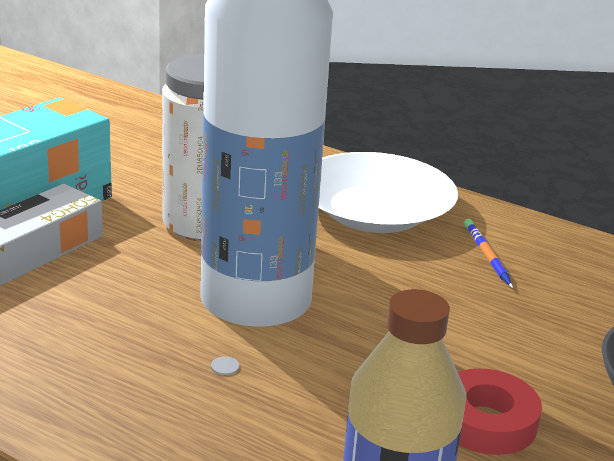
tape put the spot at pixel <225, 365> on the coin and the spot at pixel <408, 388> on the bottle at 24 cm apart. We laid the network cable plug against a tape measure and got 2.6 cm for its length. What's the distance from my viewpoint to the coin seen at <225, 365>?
Approximately 71.9 cm

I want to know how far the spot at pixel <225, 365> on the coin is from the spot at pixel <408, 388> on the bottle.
24 cm

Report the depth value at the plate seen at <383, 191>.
Approximately 95.7 cm

